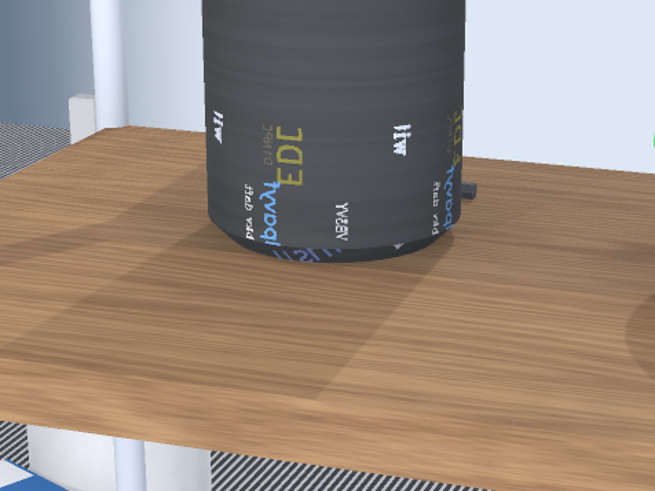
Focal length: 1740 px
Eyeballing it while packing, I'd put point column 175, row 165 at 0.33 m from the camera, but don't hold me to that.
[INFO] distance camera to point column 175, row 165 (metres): 0.59
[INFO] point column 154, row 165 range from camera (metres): 0.59
